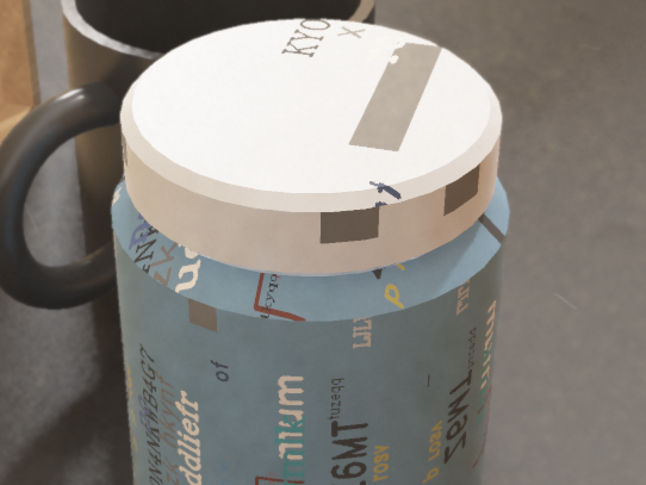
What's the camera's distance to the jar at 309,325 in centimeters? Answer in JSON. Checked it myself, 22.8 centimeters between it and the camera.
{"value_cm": 22.8}
